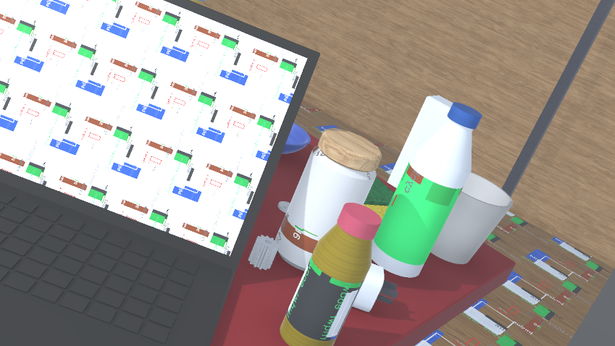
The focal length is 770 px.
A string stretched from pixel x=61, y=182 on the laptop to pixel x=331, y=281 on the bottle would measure 23 centimeters.
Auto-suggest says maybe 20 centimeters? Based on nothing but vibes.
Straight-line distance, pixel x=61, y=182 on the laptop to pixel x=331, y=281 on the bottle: 23 centimeters.
